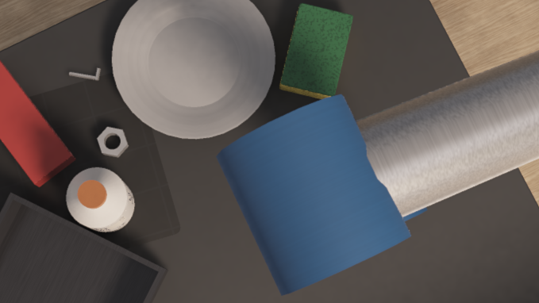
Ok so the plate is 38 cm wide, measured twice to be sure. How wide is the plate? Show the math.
Actual size ≈ 38.0 cm, as given
There's nothing to calculate: the width is 38.0 cm.
